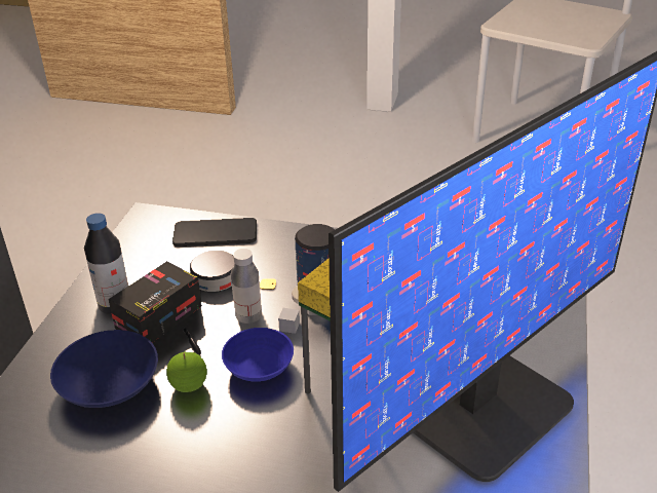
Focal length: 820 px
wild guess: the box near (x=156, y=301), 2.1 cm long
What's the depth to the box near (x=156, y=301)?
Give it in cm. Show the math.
True span ~ 15.4 cm
Endpoints: (117, 329), (197, 276)
Span in the image = sqrt((197 - 117)**2 + (329 - 276)**2) = 96 px
Depth = focal length * true span / span in the image = 820 * 15.4 / 96 = 131.5 cm
